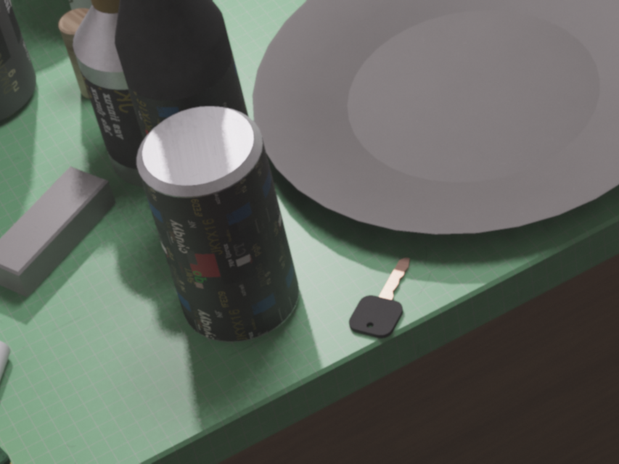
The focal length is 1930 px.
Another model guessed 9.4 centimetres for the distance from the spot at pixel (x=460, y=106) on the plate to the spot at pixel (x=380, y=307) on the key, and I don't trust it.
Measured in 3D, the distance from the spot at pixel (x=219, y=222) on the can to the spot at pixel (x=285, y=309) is 8.8 centimetres.
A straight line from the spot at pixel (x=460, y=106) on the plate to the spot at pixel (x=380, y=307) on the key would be 16.1 centimetres long.
